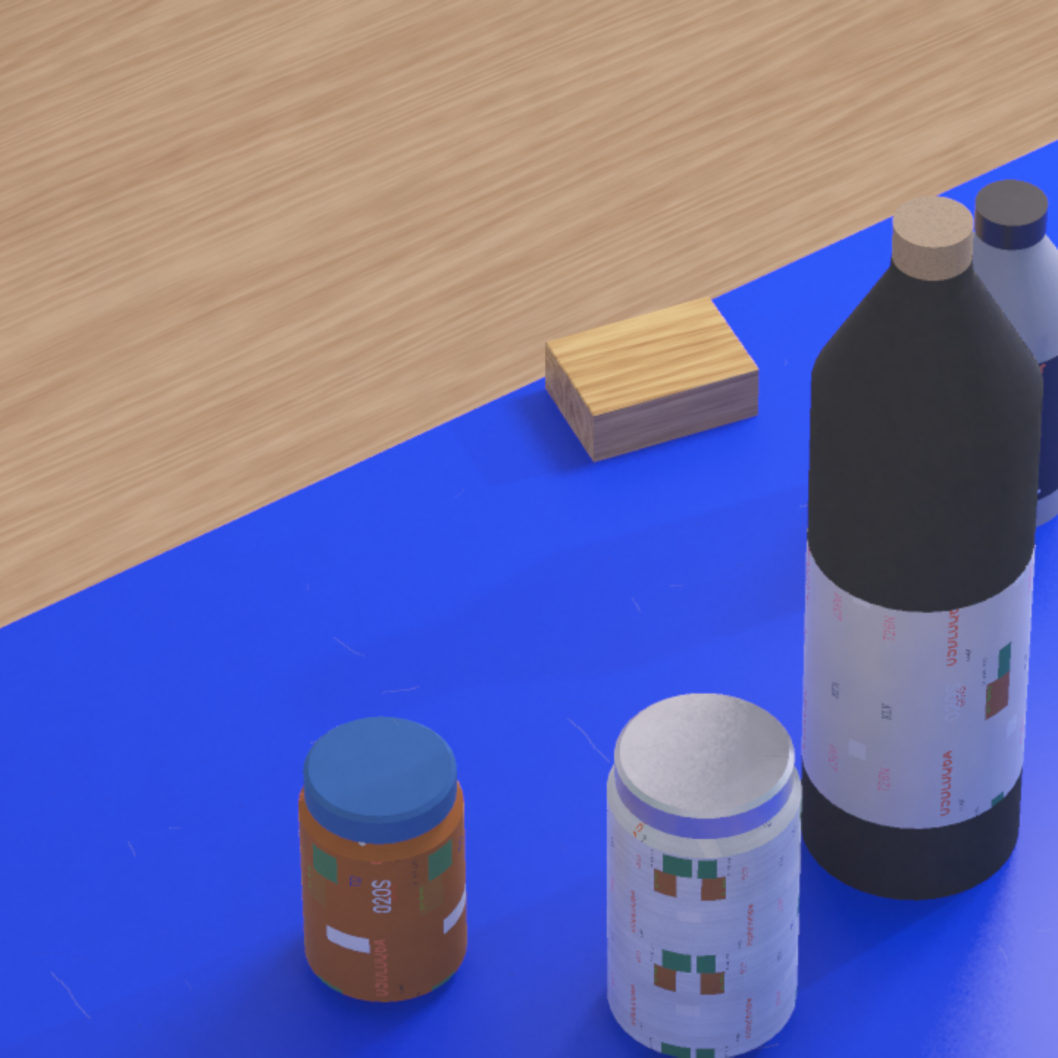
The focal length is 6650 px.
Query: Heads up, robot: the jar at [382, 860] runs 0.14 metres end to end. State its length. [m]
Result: 0.14 metres
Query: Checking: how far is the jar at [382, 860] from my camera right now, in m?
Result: 3.15 metres
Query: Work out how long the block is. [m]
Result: 0.1 metres
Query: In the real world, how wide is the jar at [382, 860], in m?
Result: 0.08 metres
